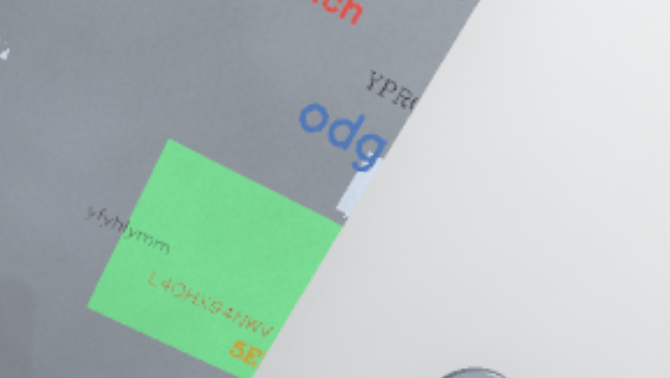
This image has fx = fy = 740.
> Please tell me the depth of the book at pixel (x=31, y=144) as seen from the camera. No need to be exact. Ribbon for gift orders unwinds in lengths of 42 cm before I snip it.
13 cm
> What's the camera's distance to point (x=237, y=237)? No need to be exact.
14 cm
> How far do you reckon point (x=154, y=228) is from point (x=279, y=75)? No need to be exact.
4 cm
